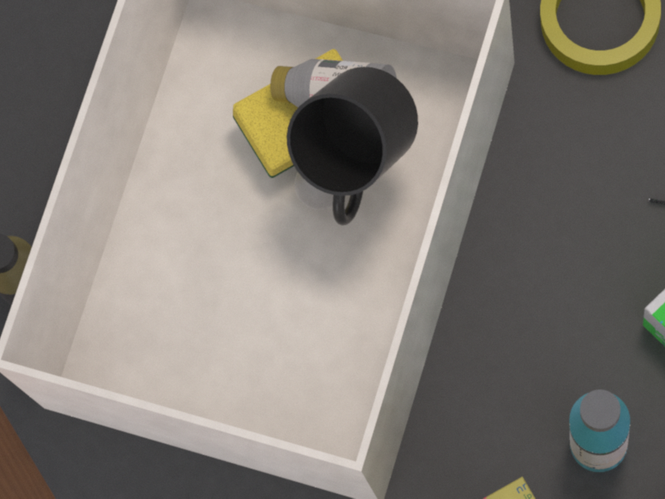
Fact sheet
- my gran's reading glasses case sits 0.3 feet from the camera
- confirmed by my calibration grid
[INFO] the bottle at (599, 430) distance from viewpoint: 5.3 feet
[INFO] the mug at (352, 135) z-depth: 5.7 feet
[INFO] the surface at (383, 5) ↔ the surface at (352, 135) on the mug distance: 0.4 feet
